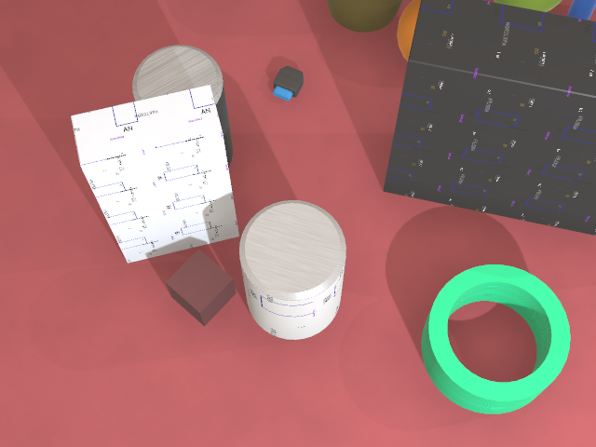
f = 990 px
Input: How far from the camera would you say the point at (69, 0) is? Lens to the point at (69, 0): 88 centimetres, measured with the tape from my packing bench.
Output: 88 centimetres
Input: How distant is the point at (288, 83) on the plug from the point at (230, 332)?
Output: 22 centimetres
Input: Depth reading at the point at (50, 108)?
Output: 83.9 centimetres
